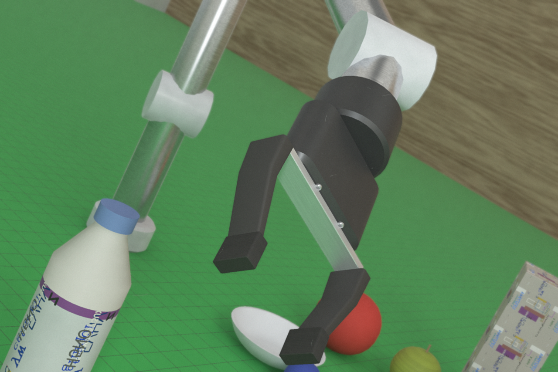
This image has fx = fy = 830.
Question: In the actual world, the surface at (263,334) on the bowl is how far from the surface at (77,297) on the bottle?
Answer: 15.7 inches.

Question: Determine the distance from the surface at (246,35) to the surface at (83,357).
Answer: 148.1 inches.

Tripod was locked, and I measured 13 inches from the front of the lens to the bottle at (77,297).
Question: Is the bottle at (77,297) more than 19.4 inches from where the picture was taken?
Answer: No.

